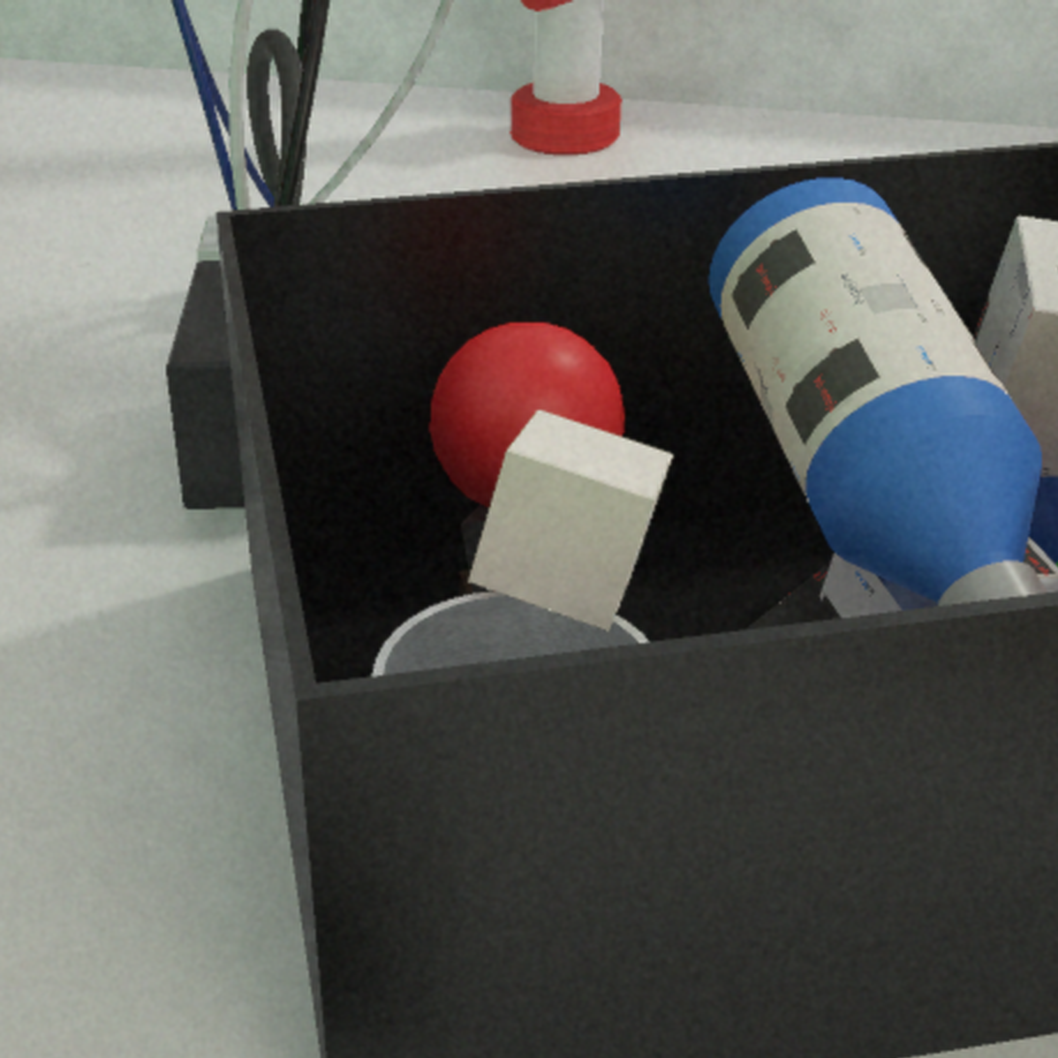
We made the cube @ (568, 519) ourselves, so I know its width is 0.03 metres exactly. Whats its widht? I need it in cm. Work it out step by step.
Actual span = 3.0 cm (given)
Answer: 3.0 cm
